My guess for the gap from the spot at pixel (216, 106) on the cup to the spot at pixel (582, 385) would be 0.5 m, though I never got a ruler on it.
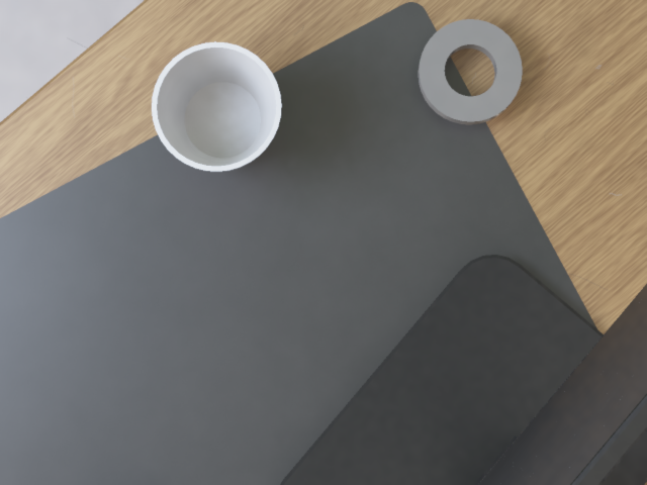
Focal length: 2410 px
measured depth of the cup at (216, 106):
1.49 m
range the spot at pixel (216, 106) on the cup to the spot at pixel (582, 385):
0.37 m
